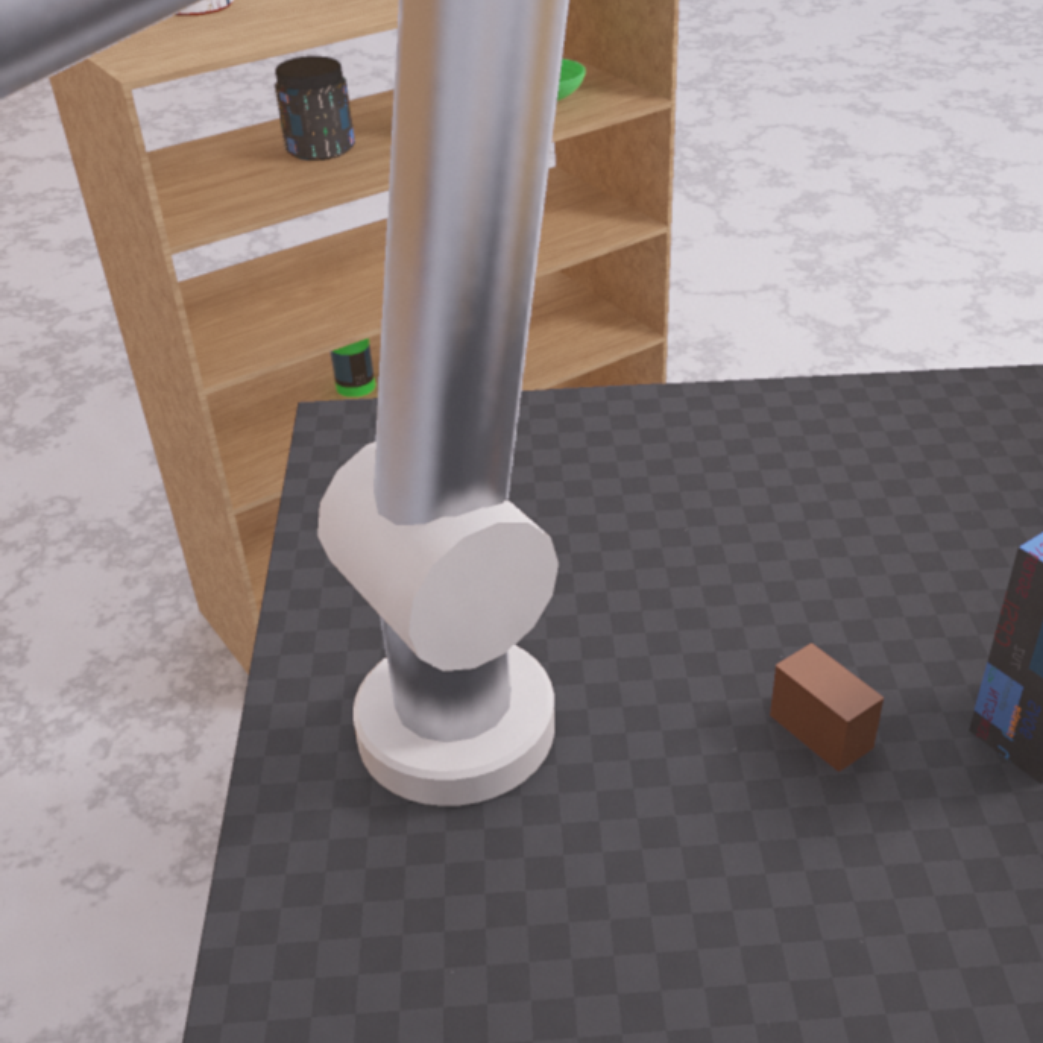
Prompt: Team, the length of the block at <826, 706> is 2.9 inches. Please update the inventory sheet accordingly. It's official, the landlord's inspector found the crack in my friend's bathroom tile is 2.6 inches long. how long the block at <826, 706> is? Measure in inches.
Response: 2.9 inches

